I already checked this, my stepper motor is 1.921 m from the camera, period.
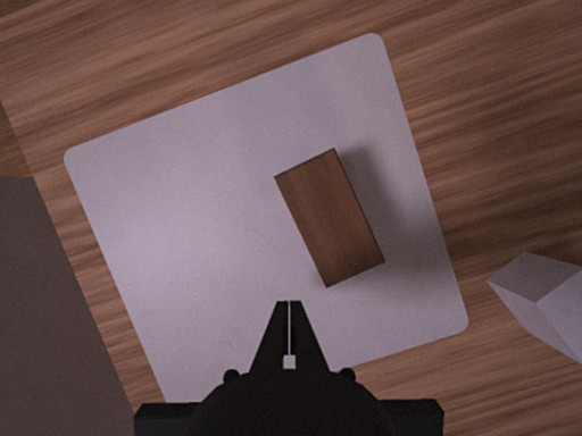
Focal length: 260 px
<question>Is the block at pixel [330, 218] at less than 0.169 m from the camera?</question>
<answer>Yes.</answer>
